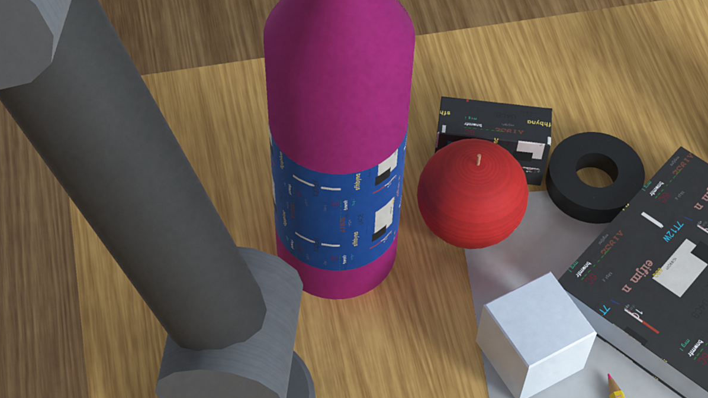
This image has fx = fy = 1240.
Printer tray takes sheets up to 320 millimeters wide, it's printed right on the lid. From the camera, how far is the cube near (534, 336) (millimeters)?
approx. 810 millimeters

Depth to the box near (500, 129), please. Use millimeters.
approx. 908 millimeters

